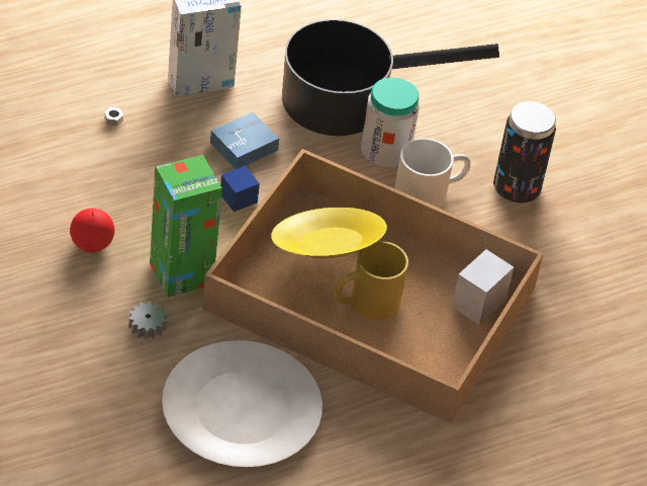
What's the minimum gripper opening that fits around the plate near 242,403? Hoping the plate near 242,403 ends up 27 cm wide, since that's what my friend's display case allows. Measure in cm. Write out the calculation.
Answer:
Distance ≈ 307.8 cm
Endpoints: (163, 403), (321, 403)
Span in pixels = 321 - 163 = 158 px
Focal length ≈ 2210 px
Real span = distance × span in pixels / focal length = 307.8 × 158 / 2210 = 22.0 cm
